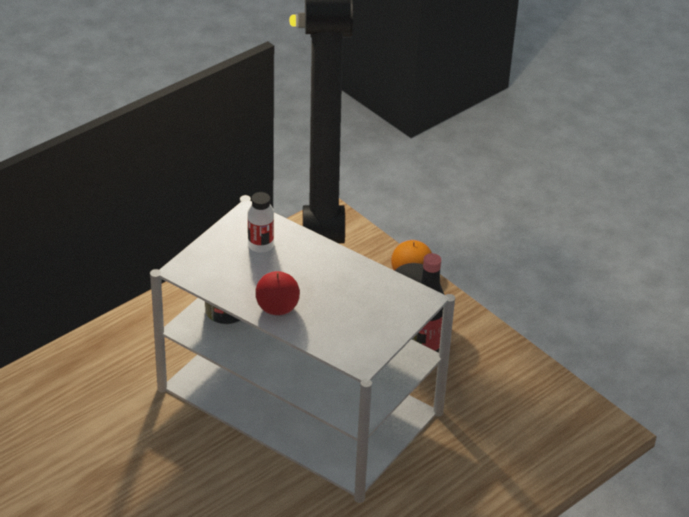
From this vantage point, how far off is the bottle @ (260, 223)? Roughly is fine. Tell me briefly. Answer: Its depth is about 2.7 meters.
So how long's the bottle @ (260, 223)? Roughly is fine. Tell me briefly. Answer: It's about 0.1 meters long.
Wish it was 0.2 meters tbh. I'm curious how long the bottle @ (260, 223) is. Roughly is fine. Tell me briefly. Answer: It's about 0.1 meters long.
